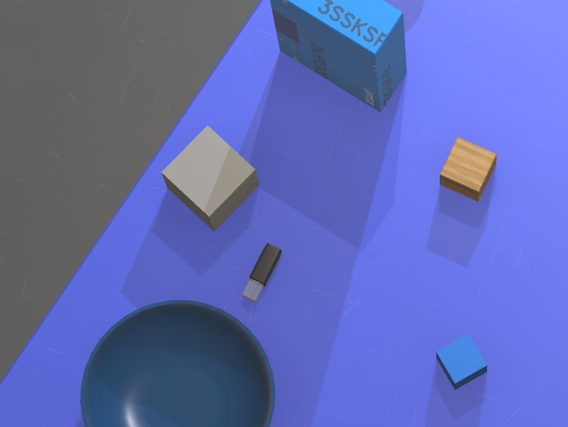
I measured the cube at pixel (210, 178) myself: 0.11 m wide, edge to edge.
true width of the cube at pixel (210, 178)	0.11 m
